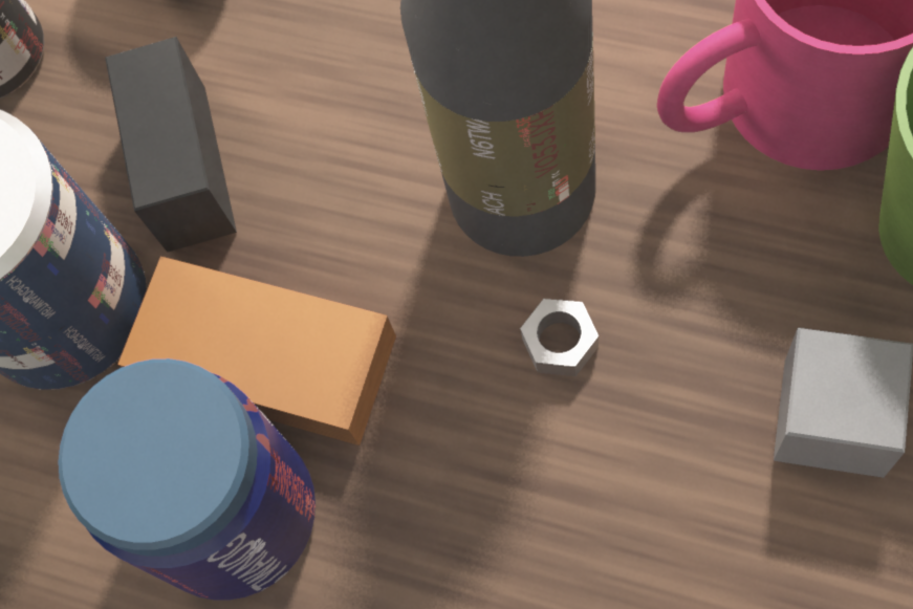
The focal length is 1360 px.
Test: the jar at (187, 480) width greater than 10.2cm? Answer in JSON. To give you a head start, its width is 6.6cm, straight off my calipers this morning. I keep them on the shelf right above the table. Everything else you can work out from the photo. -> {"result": false}
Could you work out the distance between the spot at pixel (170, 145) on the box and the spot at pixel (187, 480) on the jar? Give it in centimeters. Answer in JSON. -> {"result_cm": 16}
